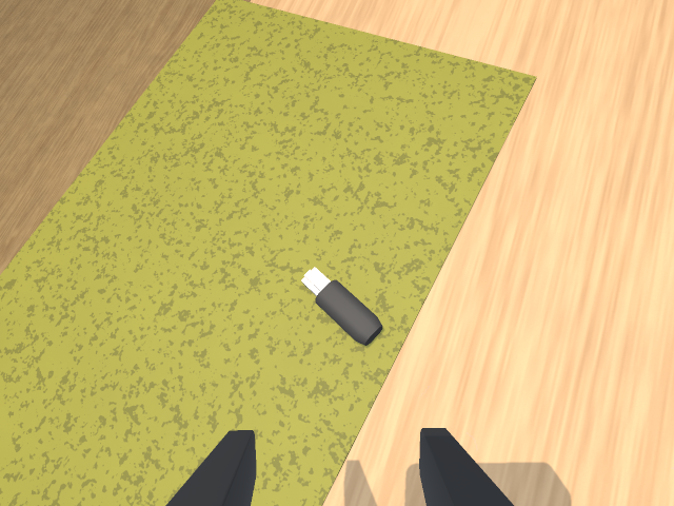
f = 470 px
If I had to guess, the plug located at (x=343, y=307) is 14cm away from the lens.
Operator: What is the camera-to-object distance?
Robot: approx. 26.1cm
